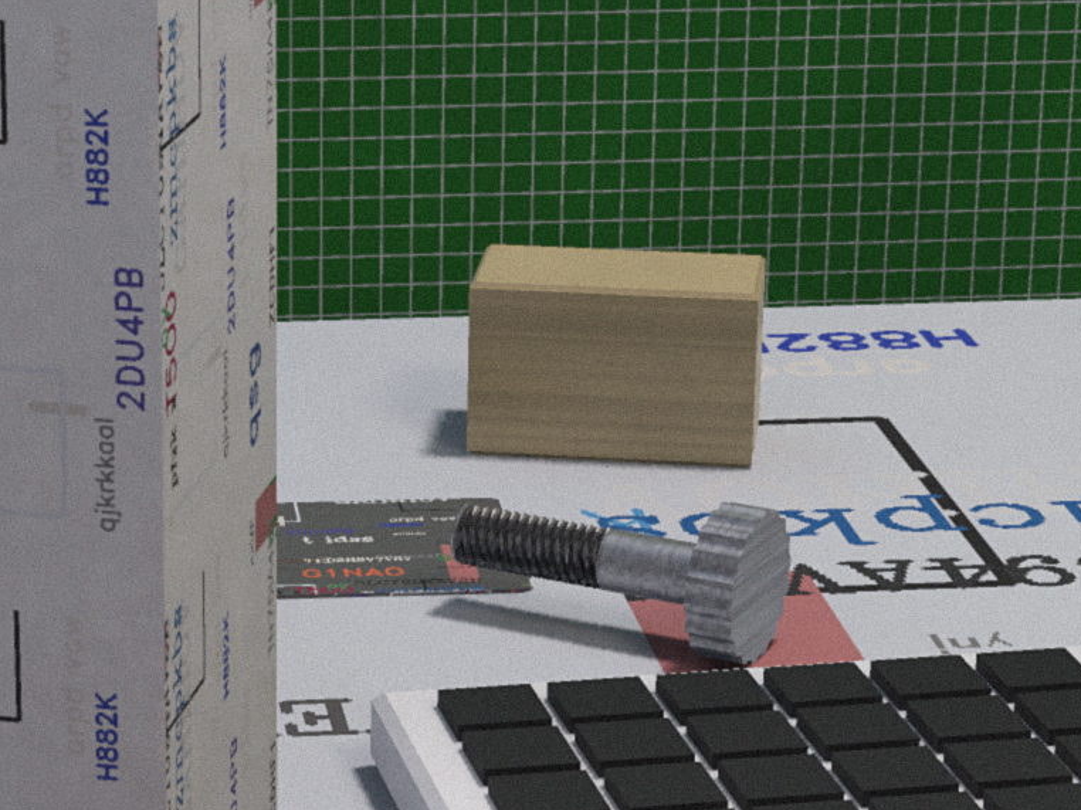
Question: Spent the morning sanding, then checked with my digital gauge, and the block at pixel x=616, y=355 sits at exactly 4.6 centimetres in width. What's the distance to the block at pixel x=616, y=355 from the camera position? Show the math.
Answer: Actual span = 4.6 cm (your figure)
Edge pixels: (468, 349), (760, 362)
Apparent span = sqrt((760 - 468)**2 + (362 - 349)**2) = 292 px
Focal length ~ 3940 px
Distance from the camera = focal length * actual span / apparent span = 3940 * 4.6 / 292 = 62.1 cm
